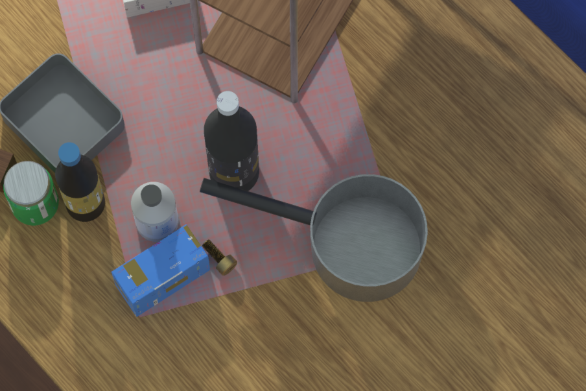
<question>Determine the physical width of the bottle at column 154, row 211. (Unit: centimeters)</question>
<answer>6 centimetres</answer>
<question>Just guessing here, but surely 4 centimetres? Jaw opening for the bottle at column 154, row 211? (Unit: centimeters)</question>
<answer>6 centimetres</answer>
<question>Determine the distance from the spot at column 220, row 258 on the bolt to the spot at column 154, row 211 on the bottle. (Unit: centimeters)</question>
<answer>14 centimetres</answer>
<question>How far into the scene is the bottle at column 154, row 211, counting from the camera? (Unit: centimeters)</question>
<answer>289 centimetres</answer>
